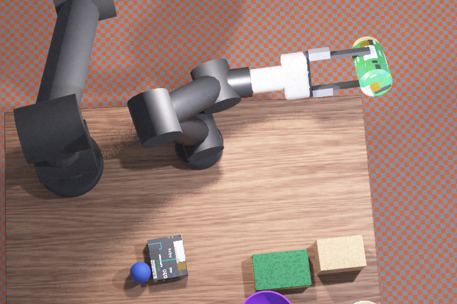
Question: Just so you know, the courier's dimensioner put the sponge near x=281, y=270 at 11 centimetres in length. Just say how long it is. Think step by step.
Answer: Actual span = 11.0 cm (from the question)
No estimate is needed, so the answer is 11.0 cm.
